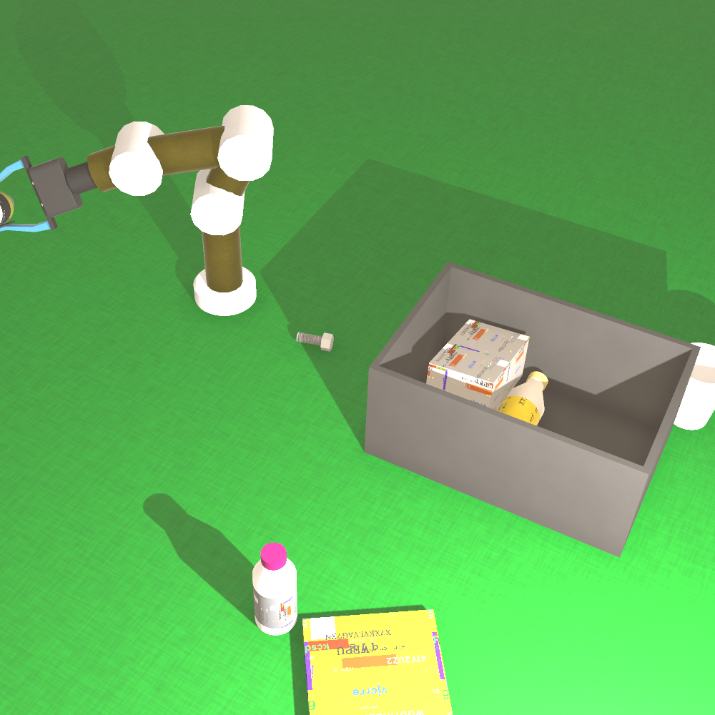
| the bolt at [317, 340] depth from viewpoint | 64in. |
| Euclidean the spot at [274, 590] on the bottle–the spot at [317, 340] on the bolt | 20.6in. |
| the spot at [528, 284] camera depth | 69.7in. |
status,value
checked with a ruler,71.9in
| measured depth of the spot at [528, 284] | 71.9in. |
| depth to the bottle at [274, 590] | 48.6in. |
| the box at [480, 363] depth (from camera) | 58.1in. |
